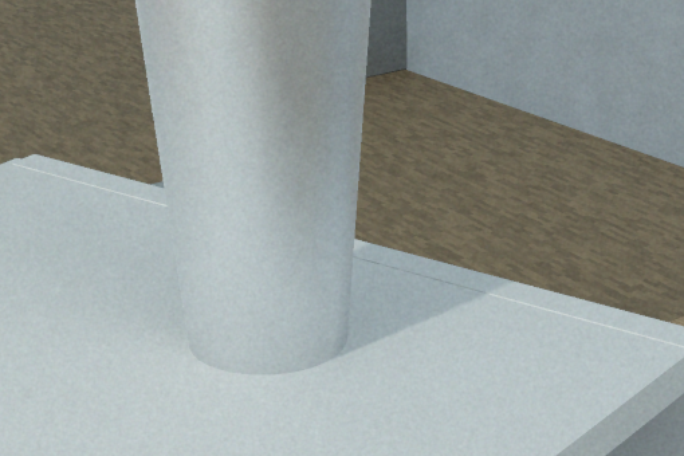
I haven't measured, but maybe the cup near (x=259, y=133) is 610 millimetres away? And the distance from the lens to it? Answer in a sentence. The z-distance from the camera to the cup near (x=259, y=133) is 504 millimetres.
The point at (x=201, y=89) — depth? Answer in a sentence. The distance from the camera to the point at (x=201, y=89) is 502 millimetres.
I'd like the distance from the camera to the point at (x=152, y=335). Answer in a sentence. The distance between the lens and the point at (x=152, y=335) is 564 millimetres.
